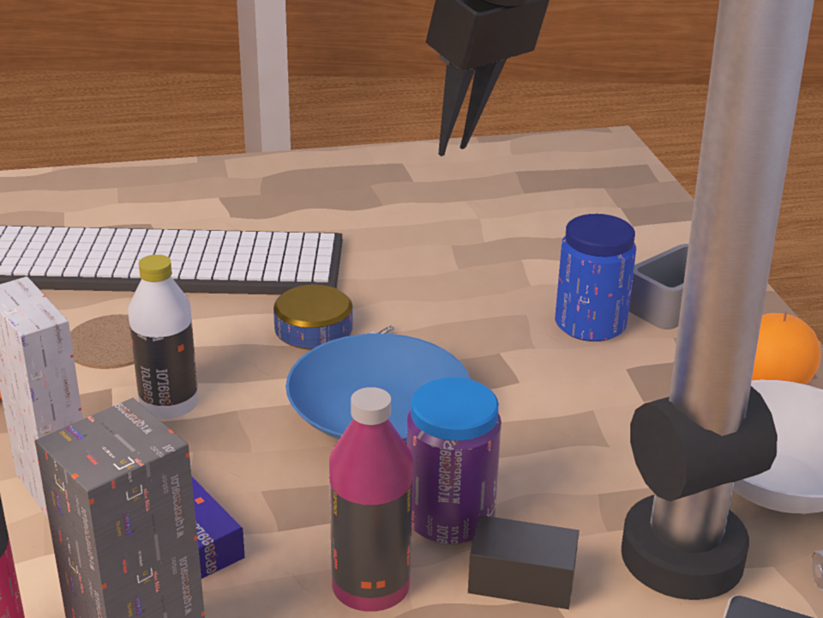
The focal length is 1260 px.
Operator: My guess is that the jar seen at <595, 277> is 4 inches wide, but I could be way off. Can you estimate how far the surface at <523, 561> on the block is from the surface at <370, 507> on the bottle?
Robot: 5 inches
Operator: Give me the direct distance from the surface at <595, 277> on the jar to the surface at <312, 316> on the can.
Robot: 12 inches
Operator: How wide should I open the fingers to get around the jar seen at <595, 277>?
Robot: 3 inches
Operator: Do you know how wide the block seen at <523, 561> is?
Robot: 3 inches
